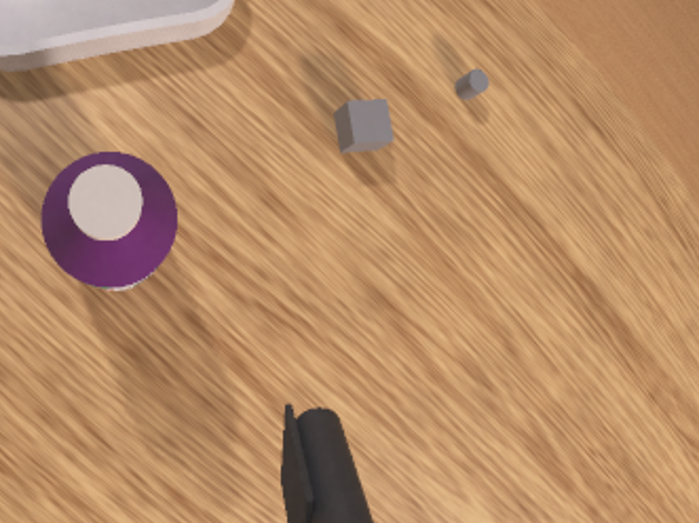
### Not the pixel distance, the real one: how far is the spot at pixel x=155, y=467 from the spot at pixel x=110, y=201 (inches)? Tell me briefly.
Looks like 9.6 in.

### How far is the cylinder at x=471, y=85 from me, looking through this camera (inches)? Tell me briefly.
19.1 in or so.

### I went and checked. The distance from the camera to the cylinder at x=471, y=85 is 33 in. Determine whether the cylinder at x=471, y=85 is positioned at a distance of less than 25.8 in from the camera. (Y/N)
N

